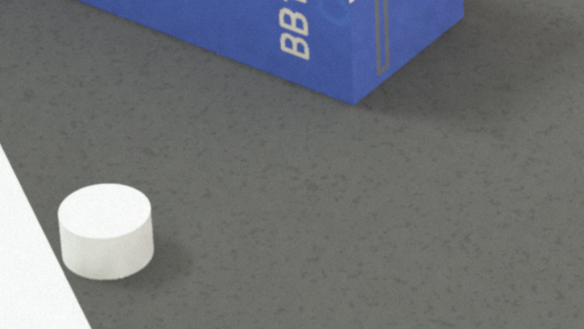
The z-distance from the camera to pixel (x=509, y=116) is 33.9 in.
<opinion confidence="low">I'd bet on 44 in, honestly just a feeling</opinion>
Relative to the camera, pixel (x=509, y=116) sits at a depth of 33.9 in.
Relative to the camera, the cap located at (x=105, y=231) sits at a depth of 32 in.
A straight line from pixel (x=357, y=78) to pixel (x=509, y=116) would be 1.4 in long.
